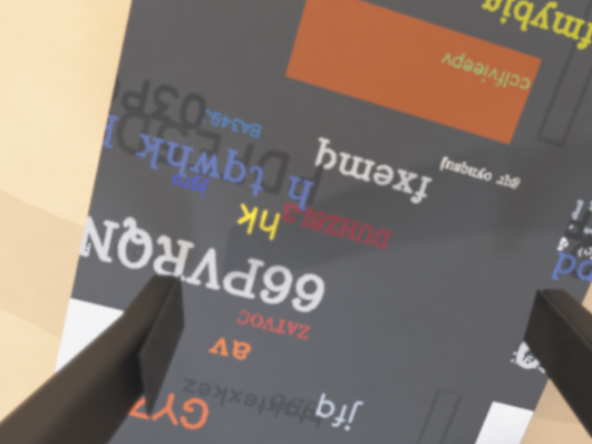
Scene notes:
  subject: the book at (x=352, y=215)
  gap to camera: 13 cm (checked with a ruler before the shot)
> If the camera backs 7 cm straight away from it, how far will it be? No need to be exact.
20 cm
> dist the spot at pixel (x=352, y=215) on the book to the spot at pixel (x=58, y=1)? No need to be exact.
10 cm
